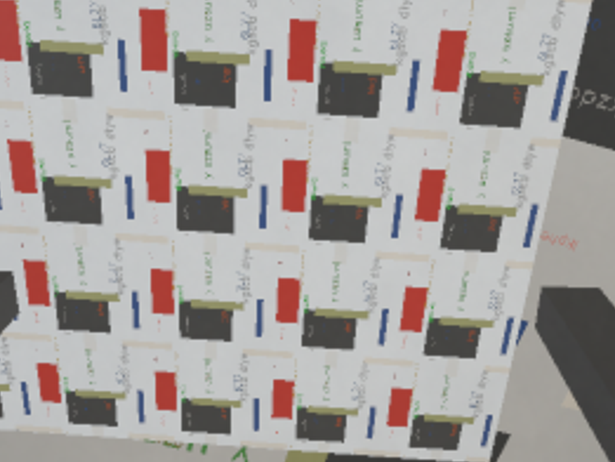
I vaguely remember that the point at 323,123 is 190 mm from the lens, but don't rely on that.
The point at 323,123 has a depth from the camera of 193 mm.
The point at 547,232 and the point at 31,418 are 236 mm apart.
